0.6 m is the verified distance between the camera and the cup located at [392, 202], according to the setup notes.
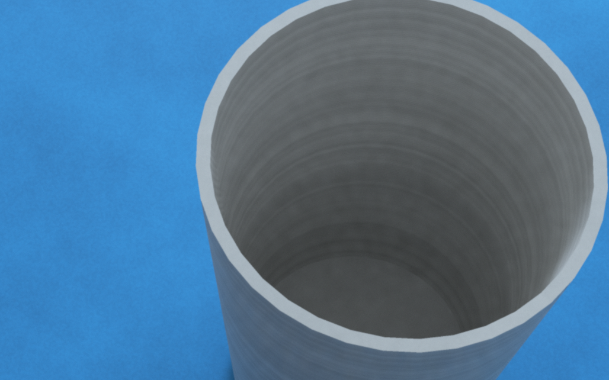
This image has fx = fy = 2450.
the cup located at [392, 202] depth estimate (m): 0.6
